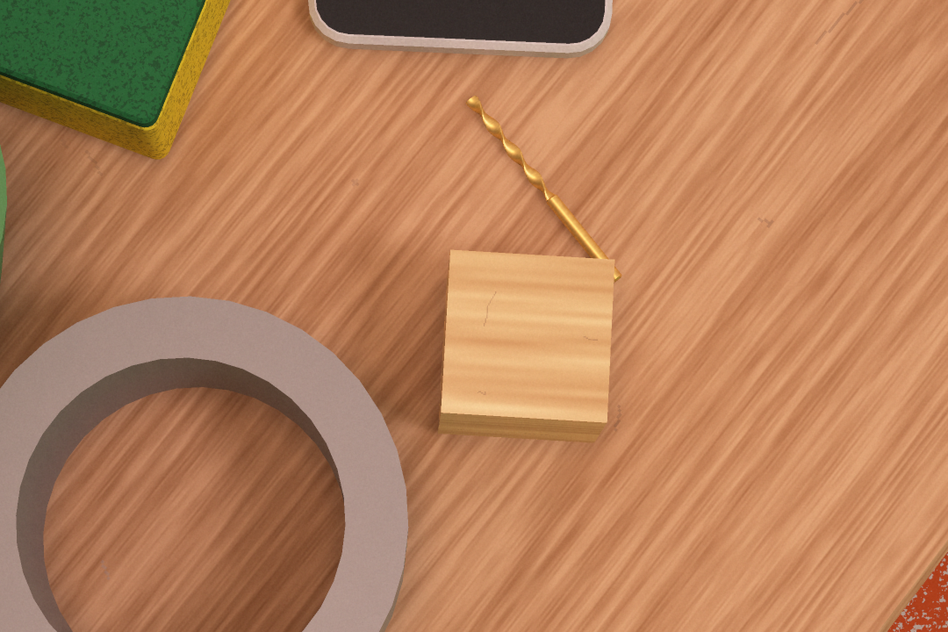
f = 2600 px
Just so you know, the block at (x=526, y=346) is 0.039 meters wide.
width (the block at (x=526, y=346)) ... 0.039 meters.
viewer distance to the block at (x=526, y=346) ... 0.608 meters.
